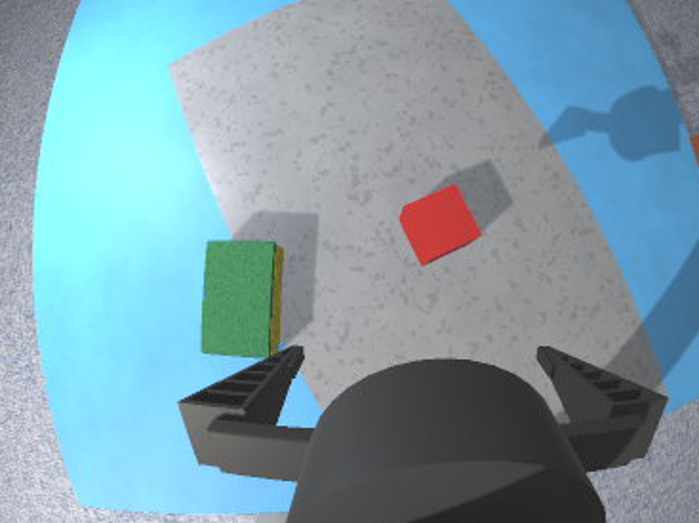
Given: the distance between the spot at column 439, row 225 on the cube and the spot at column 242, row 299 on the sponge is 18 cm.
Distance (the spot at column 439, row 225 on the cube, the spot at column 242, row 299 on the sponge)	18 cm
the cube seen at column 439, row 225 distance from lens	31 cm
